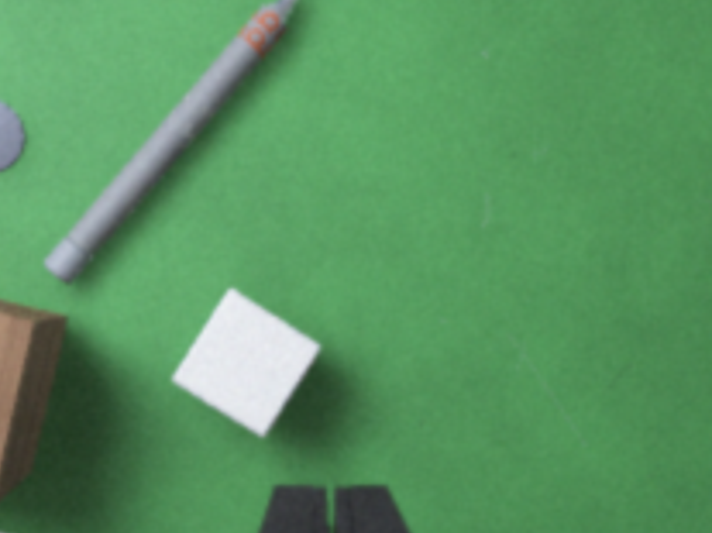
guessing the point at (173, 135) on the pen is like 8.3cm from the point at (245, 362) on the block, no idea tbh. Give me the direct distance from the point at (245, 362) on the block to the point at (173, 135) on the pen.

Roughly 7.2cm

